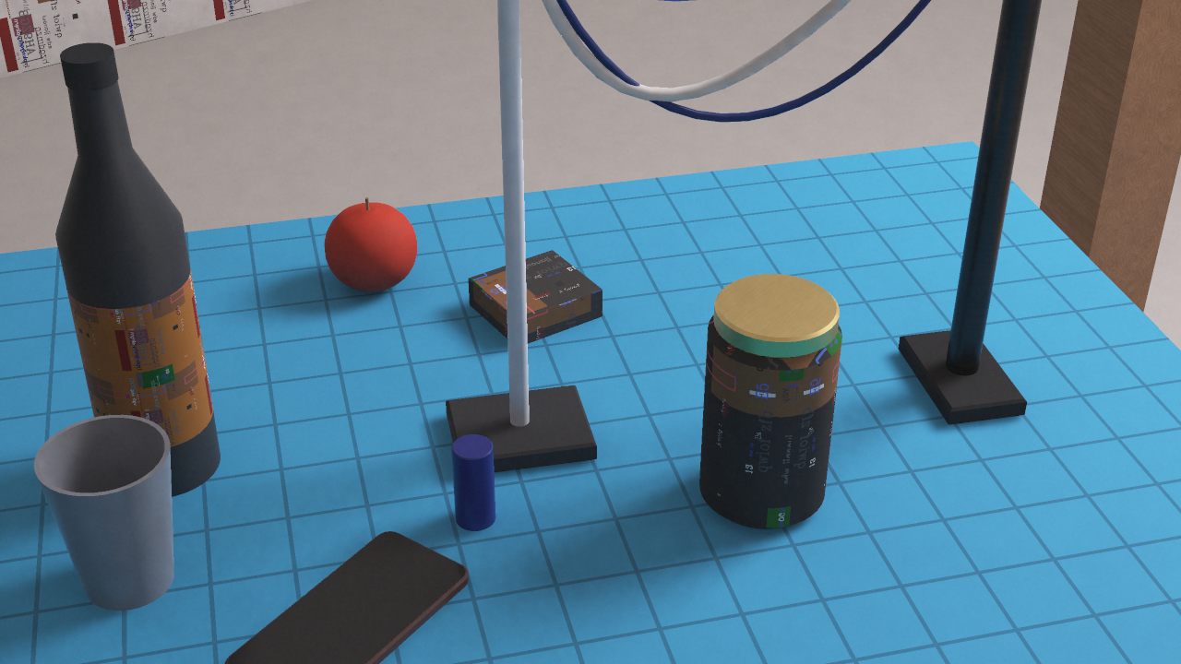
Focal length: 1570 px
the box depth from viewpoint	47.3 in
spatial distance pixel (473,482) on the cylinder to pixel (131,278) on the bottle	9.6 in
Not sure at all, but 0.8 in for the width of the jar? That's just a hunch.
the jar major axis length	6.4 in
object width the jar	3.2 in
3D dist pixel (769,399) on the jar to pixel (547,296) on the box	11.6 in
